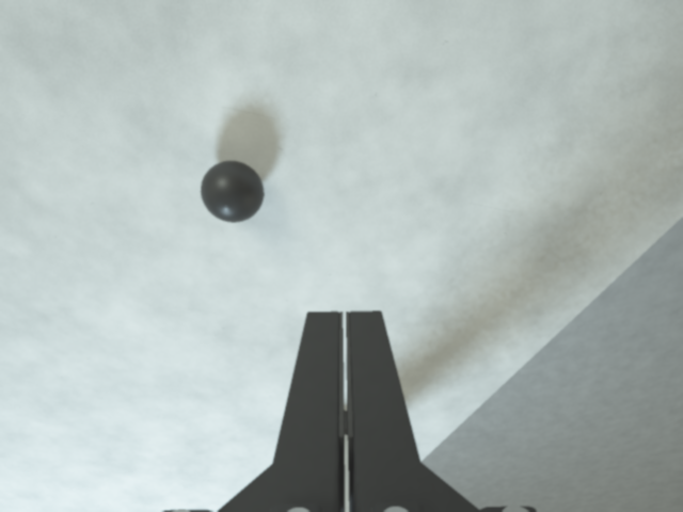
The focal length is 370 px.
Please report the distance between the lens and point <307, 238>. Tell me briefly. About 11.3 inches from the camera.
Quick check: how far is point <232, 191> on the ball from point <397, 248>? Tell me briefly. Somewhere around 5.3 inches.
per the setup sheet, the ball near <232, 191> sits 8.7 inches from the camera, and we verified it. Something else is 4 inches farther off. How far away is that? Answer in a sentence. That would be 12.7 inches.
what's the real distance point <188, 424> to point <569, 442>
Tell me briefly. Straight line: 94.5 inches.
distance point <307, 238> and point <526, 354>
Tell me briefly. 10.1 inches
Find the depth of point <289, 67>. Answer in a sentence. It's 8.5 inches away.
